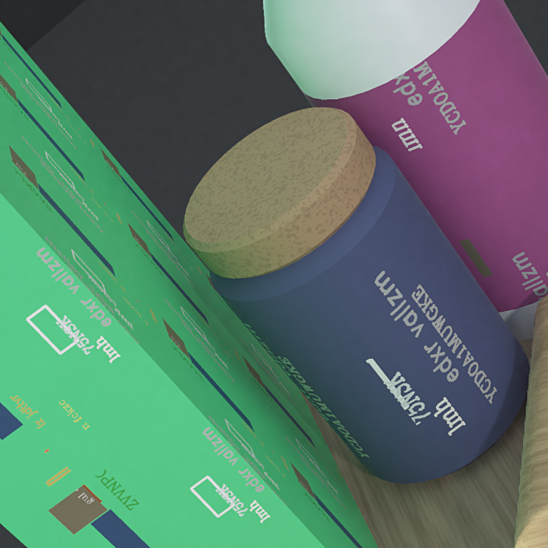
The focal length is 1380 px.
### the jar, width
The jar measures 6.5 cm across.

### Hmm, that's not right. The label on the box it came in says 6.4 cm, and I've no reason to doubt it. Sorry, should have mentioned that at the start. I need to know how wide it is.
The width of the jar is 6.4 cm.

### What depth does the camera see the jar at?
The distance between the lens and the jar is 39.2 cm.

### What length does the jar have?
Along its longest axis, the jar measures 12.3 cm.

